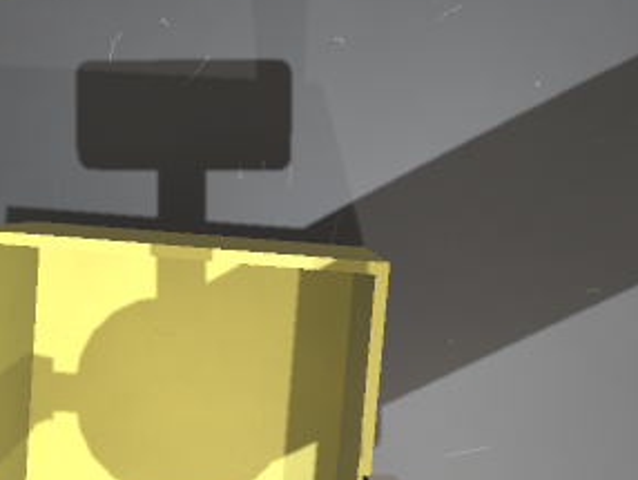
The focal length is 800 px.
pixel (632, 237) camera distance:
252mm
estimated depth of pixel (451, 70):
247mm
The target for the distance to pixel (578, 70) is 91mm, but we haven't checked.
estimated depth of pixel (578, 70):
249mm
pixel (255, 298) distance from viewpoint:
245mm
